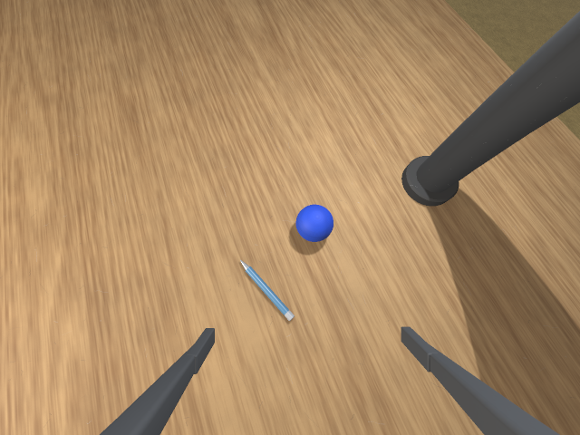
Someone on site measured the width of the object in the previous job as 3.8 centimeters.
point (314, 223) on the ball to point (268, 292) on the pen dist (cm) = 11.9
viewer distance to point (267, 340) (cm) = 34.3
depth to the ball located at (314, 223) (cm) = 34.7
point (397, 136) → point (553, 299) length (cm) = 35.3
